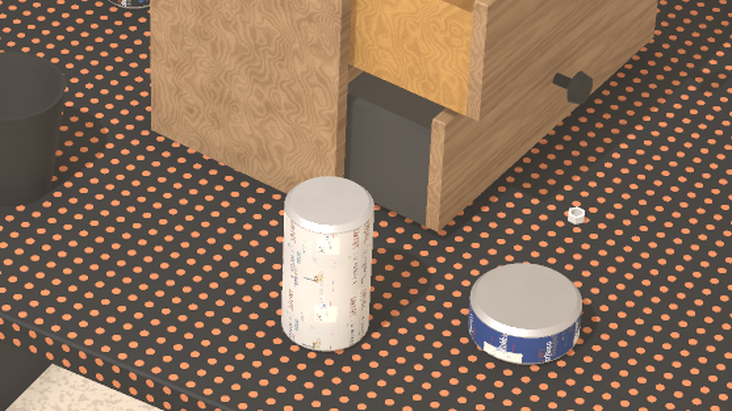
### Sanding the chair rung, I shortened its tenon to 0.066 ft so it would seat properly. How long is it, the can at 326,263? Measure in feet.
0.4 ft

